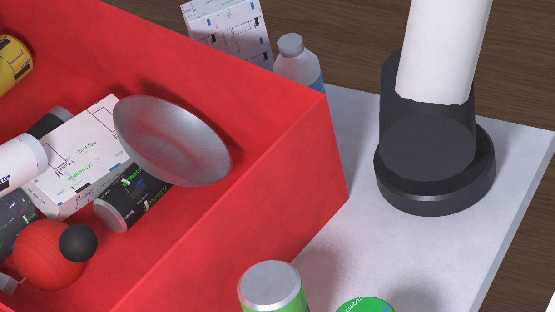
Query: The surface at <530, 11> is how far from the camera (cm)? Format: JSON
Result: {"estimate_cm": 314}
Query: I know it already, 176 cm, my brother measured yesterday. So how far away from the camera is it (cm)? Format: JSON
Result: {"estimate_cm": 176}
